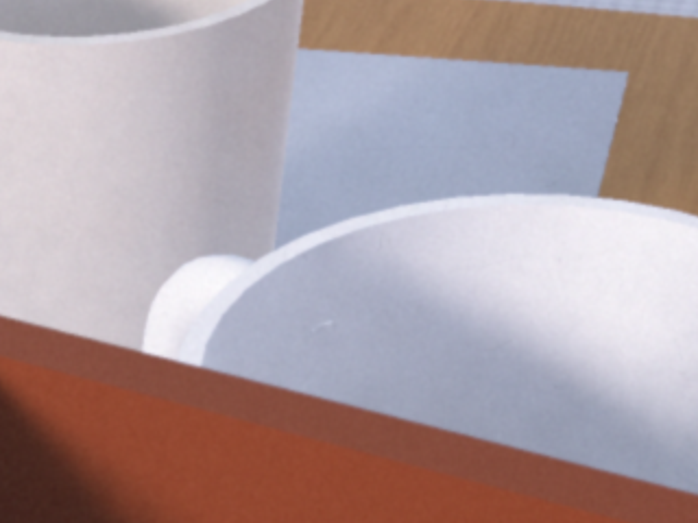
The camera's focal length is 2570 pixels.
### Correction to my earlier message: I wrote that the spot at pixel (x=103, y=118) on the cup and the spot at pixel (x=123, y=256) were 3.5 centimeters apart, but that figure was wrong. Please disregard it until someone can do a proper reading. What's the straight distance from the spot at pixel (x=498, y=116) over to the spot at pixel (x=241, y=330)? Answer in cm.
Approximately 24.1 centimeters.

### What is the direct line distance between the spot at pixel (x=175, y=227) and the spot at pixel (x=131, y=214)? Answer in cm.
I'd say 0.9 centimeters.

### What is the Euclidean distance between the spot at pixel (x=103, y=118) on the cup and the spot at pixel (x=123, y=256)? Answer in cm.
Around 2.9 centimeters, point to point.

